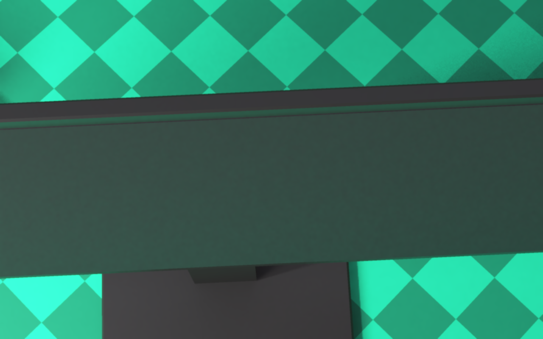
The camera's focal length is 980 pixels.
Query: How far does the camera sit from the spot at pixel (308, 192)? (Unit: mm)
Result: 525 millimetres
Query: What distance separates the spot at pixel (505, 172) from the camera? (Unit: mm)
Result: 504 millimetres
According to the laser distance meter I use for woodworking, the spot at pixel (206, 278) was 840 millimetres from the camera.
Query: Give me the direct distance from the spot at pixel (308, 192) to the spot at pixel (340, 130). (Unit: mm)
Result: 108 millimetres
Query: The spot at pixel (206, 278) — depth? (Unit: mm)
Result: 840 millimetres
